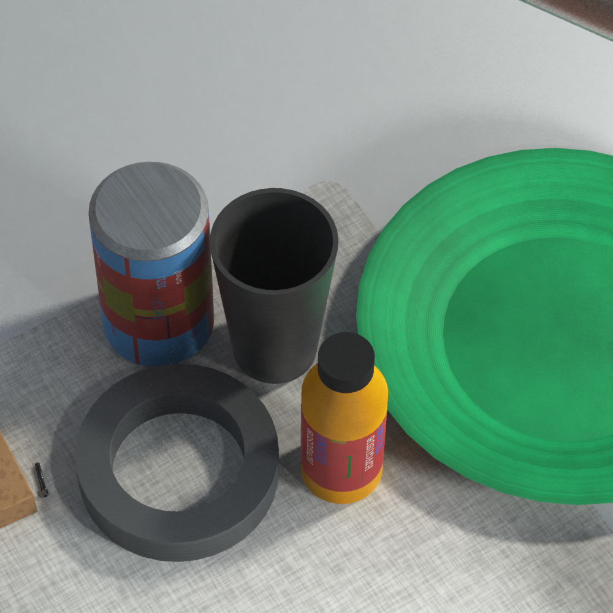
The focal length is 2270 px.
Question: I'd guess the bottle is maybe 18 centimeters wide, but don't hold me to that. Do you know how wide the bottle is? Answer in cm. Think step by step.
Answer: Depth ≈ 123.1 cm
Edges: (301, 415), (385, 419)
Apparent span = √((385 − 301)² + (419 − 415)²) = 84 px
Physical span = depth × apparent span / focal length = 123.1 × 84 / 2270 = 4.6 cm
